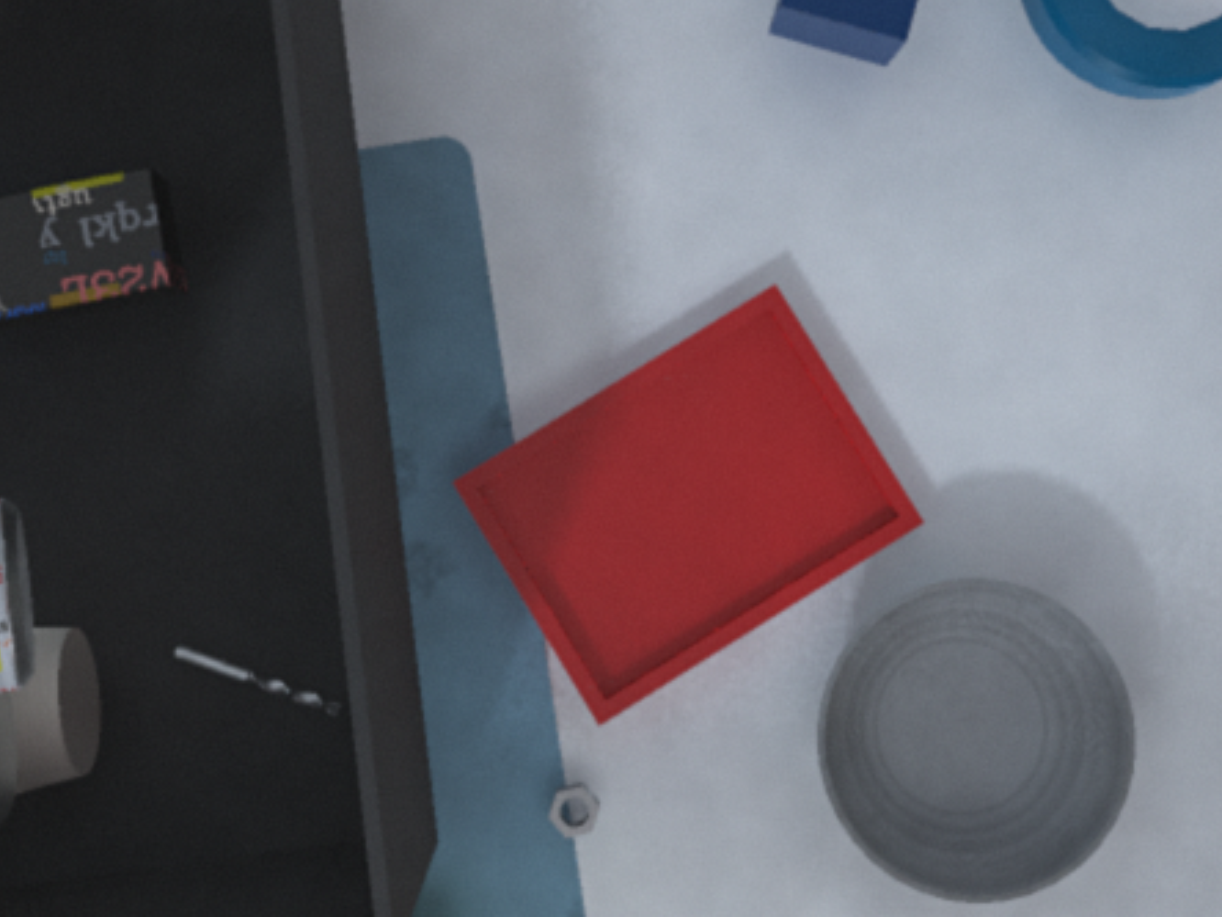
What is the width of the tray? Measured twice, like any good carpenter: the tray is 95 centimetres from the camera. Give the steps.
Depth = 95.0 cm (given)
Edge pixels: (526, 604), (848, 403)
Span in pixels = sqrt((848 - 526)**2 + (604 - 403)**2) = 380 px
Focal length ~ 1830 px
Physical span = depth * span in pixels / focal length = 95.0 * 380 / 1830 = 19.7 cm
